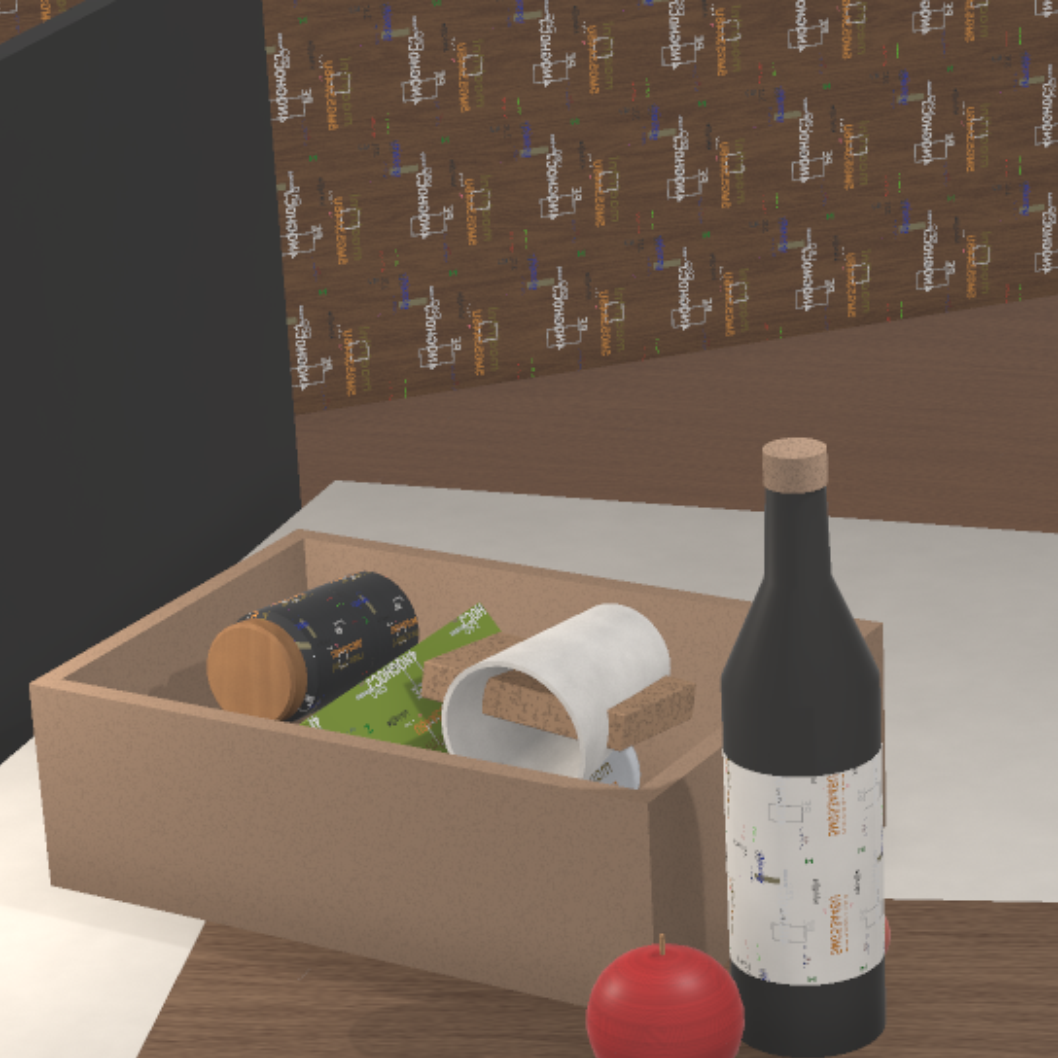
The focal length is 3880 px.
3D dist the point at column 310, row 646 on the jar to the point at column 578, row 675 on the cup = 0.18m.
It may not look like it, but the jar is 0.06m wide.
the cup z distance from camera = 2.01m.
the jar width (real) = 0.06m.
